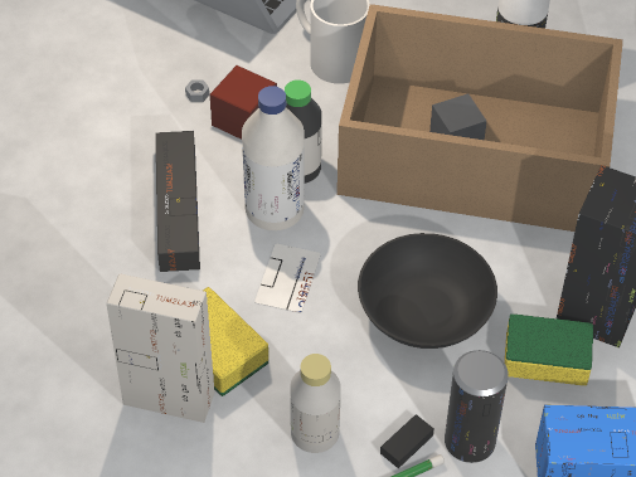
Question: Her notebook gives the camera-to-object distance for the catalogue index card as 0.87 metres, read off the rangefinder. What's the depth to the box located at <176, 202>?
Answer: 1.76 metres

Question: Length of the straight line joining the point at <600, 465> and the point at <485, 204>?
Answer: 0.38 metres

